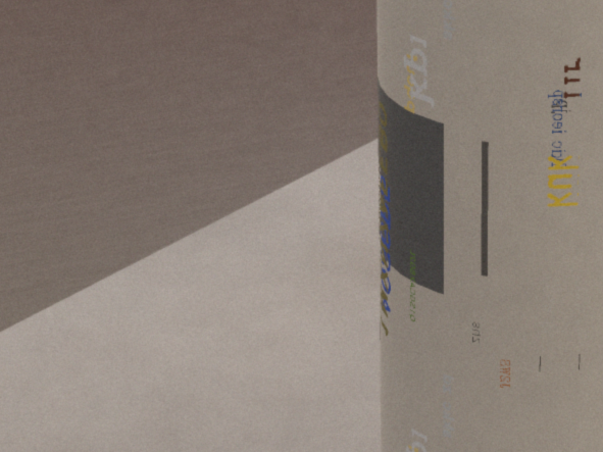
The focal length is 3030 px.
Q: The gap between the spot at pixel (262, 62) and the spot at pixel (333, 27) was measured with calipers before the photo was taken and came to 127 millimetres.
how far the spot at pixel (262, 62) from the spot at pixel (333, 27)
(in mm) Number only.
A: 127
